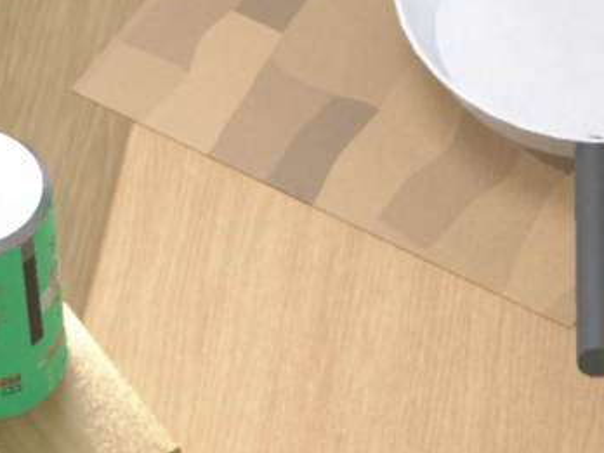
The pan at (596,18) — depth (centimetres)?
171.3
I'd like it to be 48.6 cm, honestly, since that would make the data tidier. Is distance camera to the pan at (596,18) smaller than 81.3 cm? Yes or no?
no
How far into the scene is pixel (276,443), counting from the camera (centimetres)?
153.2
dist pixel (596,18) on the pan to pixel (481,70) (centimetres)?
8.2
